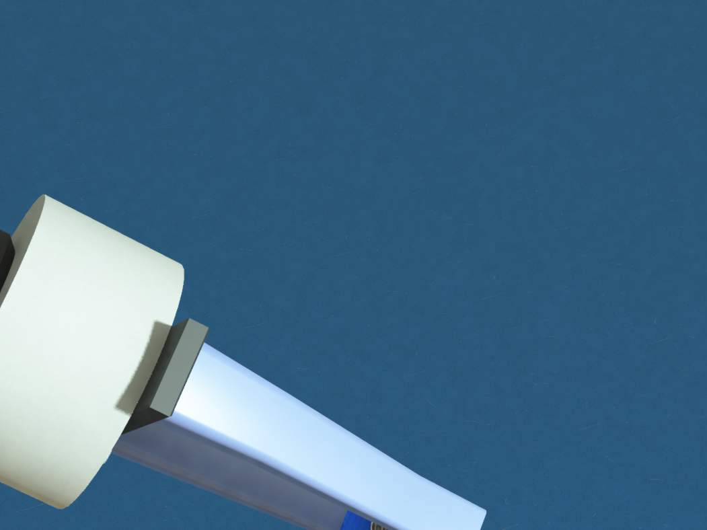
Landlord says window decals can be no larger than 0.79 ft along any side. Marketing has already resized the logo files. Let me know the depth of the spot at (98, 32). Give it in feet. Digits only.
11.8
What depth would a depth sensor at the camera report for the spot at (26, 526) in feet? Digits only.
7
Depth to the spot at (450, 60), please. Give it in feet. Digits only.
11.5
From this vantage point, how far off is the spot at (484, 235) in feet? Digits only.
9.3
